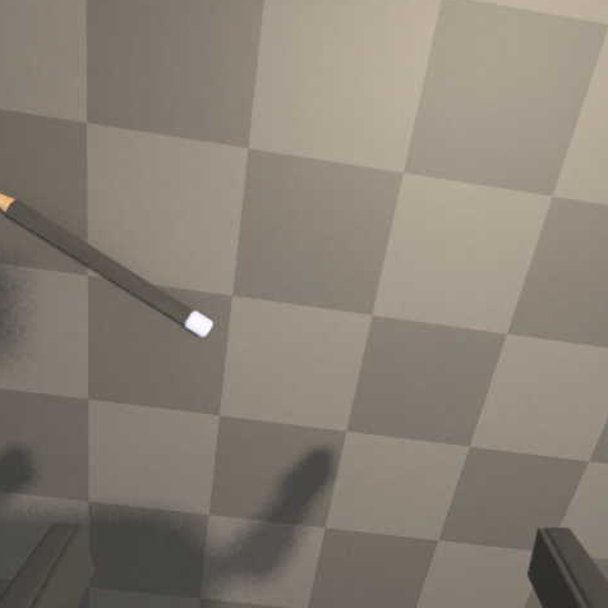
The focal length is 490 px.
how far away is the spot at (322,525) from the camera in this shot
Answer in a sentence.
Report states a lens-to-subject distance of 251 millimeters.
The spot at (322,525) is at a depth of 251 millimeters.
